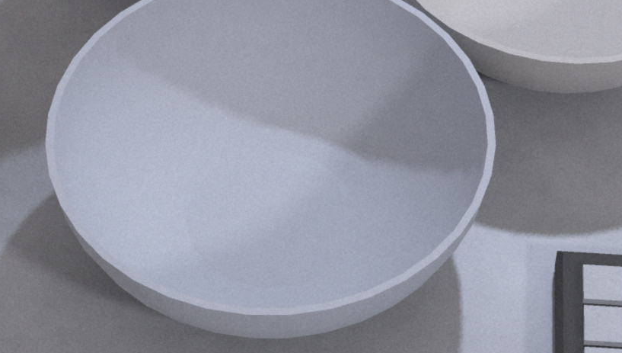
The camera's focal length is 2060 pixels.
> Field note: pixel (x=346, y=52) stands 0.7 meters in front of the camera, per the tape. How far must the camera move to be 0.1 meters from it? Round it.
0.6 meters
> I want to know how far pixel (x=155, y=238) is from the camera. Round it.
0.67 meters
